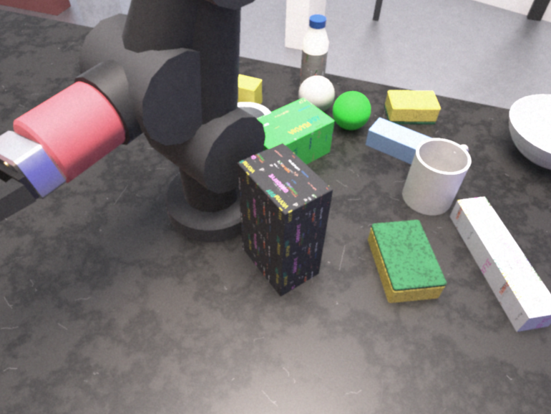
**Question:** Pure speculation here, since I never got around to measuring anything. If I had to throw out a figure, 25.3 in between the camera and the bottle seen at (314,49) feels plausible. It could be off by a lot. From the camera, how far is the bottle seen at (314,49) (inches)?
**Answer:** 31.6 in

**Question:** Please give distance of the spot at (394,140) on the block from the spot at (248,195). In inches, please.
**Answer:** 13.1 in

